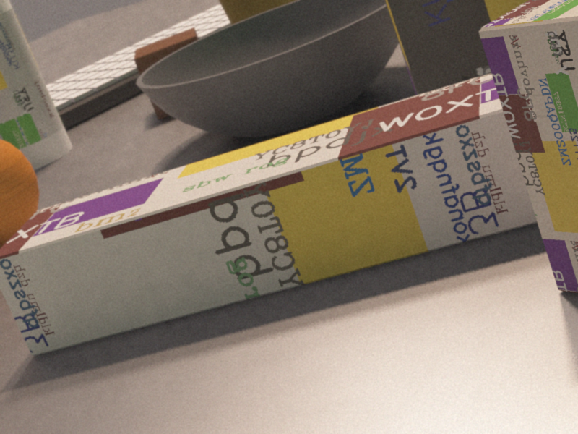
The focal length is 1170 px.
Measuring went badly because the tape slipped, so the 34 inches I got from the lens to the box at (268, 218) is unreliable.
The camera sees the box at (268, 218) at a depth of 14.8 inches.
